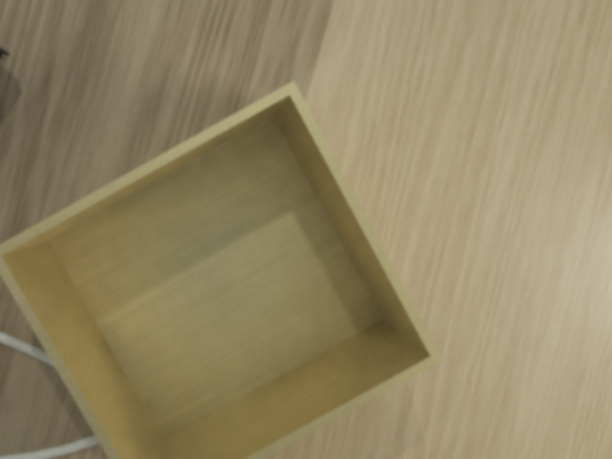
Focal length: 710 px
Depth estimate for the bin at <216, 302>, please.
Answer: Its depth is about 38.1 centimeters.
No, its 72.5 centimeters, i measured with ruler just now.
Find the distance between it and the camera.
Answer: It's 72.5 centimeters.
